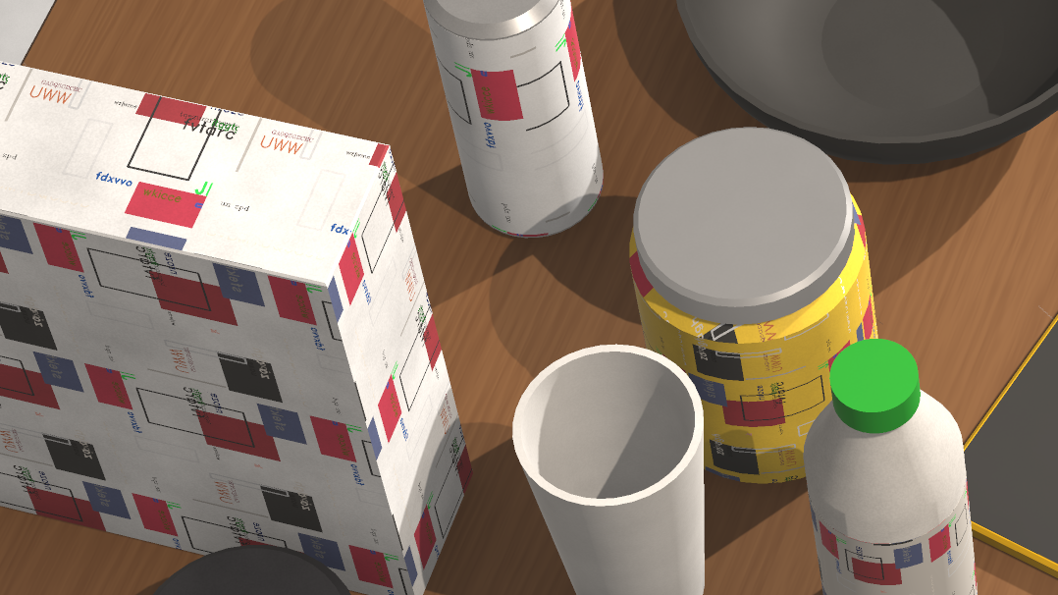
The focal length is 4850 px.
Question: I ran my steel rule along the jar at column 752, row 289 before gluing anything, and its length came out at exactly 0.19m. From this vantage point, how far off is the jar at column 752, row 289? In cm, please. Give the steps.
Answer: Actual span = 19.0 cm (given)
Opposite edges: (725, 130), (792, 479)
Apparent span = √((792 − 725)² + (479 − 130)²) = 355 px
Distance = focal length × actual span / apparent span = 4850 × 19.0 / 355 = 259.6 cm
